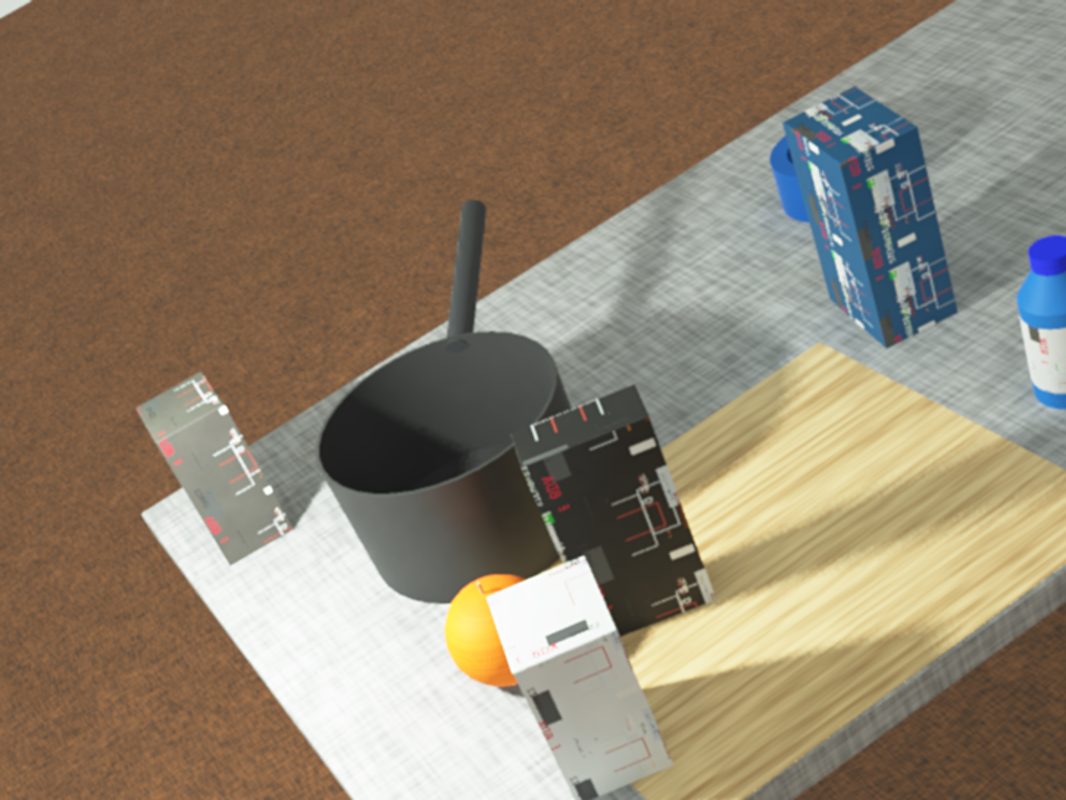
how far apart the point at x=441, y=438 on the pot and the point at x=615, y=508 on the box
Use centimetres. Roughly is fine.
They're about 32 centimeters apart.
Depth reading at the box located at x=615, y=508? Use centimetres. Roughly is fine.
I'd estimate 116 centimeters.
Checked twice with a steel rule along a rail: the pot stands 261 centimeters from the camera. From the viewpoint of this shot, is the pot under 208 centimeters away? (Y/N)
N
